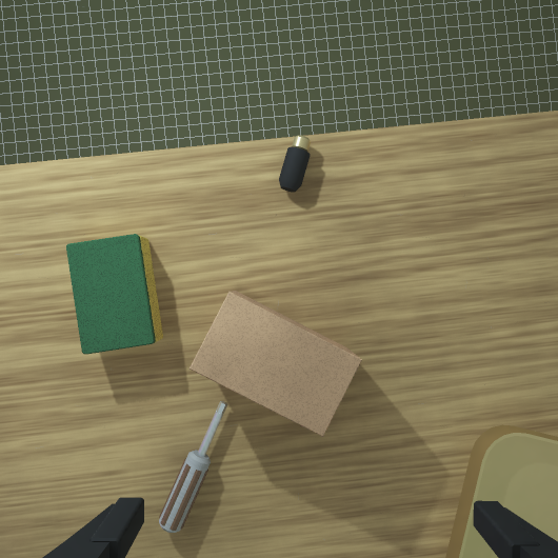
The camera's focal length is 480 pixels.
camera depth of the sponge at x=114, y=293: 41.8 centimetres
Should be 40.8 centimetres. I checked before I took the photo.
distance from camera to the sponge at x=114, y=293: 40.8 centimetres
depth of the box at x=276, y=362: 37.2 centimetres
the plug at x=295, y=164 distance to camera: 42.9 centimetres
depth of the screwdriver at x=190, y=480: 42.2 centimetres
